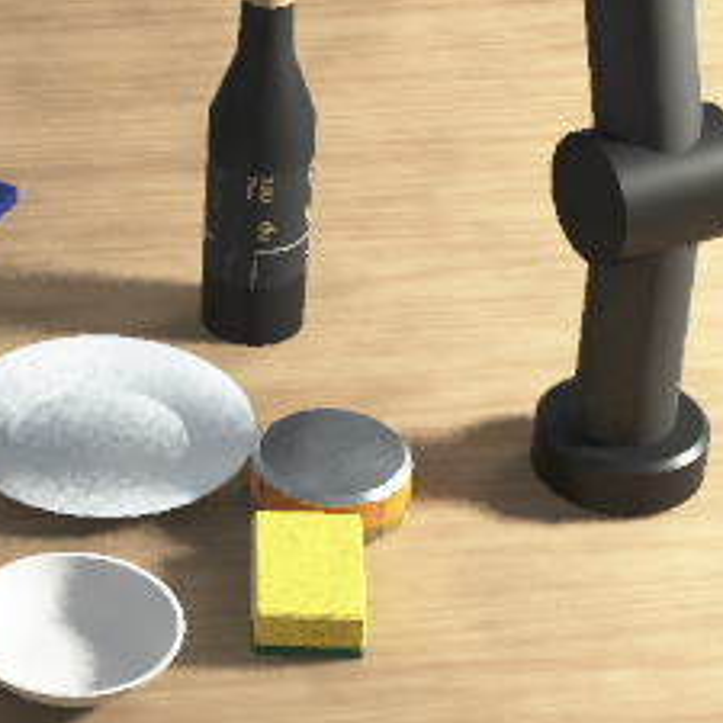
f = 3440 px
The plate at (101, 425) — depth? 1.9 metres or so.
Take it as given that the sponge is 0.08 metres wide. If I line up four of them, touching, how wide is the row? That comes to 0.32 metres.
